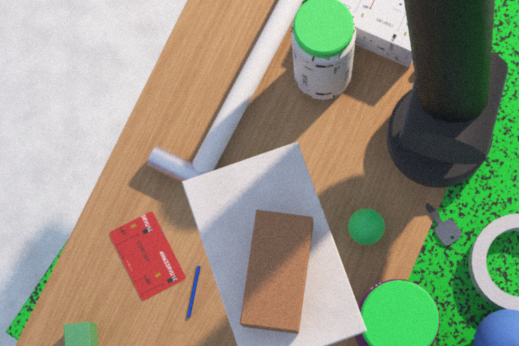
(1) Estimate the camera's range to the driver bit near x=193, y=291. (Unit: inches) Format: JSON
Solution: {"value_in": 39.9}
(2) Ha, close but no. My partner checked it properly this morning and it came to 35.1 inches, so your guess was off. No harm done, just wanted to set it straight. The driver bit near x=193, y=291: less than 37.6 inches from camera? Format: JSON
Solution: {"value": true}
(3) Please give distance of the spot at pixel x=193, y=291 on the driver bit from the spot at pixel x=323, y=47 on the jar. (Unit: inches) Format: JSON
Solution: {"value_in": 10.5}
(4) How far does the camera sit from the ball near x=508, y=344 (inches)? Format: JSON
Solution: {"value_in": 32.4}
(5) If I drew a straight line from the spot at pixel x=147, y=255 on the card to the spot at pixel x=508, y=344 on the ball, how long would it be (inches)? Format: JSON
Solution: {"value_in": 13.9}
